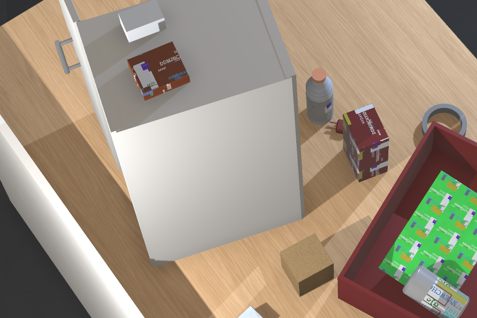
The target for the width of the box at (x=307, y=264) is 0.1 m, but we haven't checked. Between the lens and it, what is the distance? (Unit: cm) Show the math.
Actual span ≈ 9.6 cm
Edge pixels: (287, 275), (327, 253)
Apparent span = √((327 − 287)² + (275 − 253)²) = 46 px
Focal length ≈ 1590 px
Depth = focal length × actual span ÷ apparent span = 1590 × 9.6 ÷ 46 = 331.8 cm
